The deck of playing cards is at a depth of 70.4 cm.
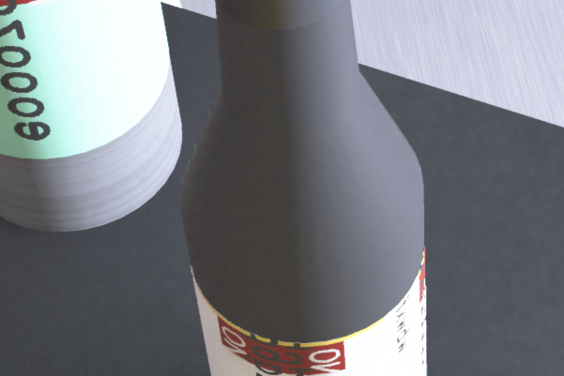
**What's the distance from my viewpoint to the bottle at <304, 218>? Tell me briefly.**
Maybe 43.5 cm.

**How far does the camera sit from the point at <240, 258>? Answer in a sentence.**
I'd estimate 44.6 cm.

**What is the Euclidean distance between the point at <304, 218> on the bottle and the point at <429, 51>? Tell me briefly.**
roughly 95.1 cm

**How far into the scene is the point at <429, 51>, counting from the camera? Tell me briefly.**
Estimated at 137.4 cm.

